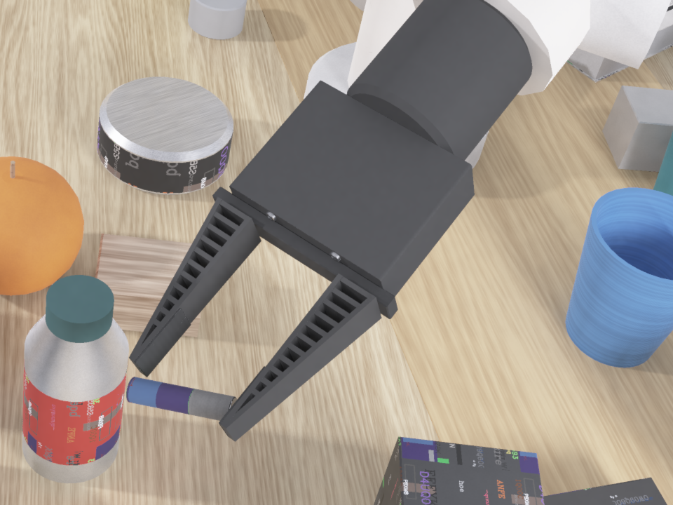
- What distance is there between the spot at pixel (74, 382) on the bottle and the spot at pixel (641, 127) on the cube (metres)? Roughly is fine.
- 0.47 m
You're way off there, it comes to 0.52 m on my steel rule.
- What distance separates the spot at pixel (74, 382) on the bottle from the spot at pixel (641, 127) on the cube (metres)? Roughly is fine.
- 0.52 m
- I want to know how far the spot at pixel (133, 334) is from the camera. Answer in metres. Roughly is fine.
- 0.75 m
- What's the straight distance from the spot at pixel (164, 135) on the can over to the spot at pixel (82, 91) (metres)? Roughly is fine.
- 0.12 m
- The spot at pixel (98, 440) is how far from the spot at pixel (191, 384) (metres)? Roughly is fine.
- 0.09 m
